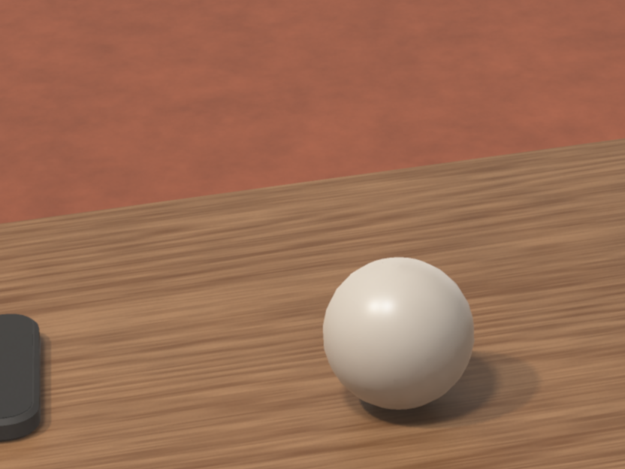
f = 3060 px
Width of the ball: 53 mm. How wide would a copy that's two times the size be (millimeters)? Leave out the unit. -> 106
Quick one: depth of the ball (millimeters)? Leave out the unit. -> 1061
